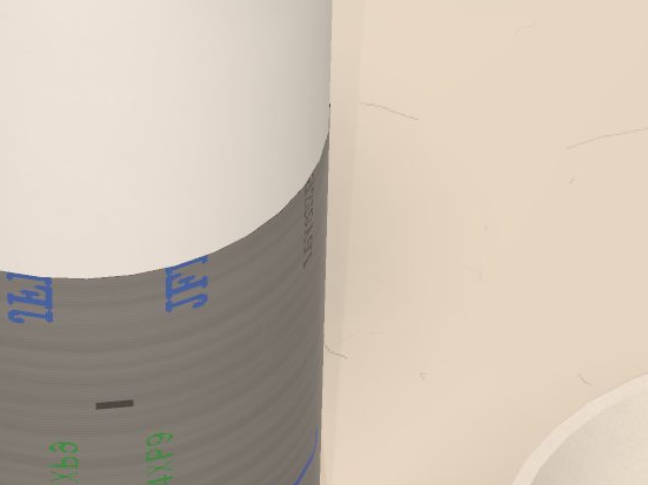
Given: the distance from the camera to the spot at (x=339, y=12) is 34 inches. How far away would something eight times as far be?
That would be 272 inches.
